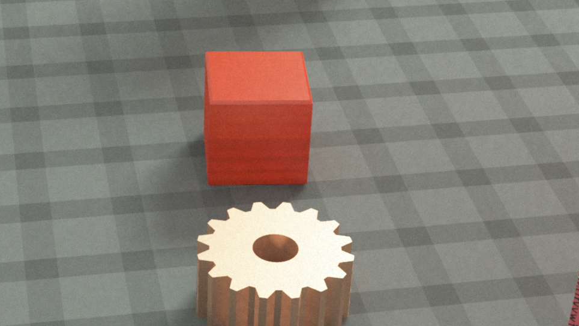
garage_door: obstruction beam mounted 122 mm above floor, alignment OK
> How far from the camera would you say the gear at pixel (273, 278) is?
The gear at pixel (273, 278) sits about 389 mm away.
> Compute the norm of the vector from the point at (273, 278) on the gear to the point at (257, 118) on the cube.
Around 74 mm, point to point.
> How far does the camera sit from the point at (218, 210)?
About 450 mm.
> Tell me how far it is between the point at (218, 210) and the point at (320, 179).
Roughly 39 mm in a straight line.
